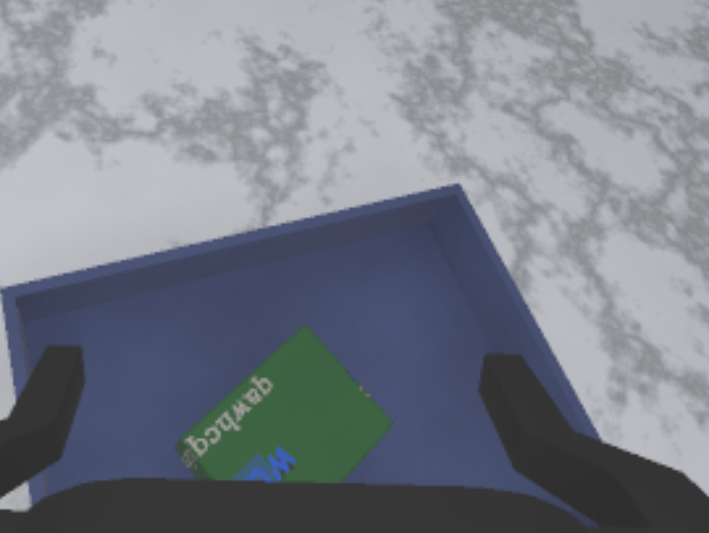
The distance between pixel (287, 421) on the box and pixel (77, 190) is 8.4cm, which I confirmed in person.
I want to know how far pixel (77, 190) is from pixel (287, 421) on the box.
8.4cm.
